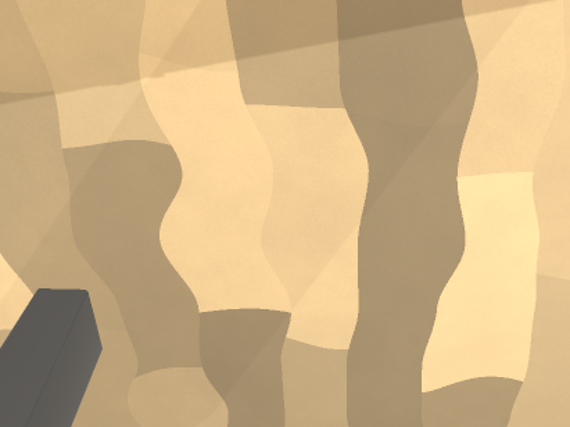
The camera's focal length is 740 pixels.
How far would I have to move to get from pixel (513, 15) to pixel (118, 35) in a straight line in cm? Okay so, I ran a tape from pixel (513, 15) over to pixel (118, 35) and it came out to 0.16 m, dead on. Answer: 16 cm
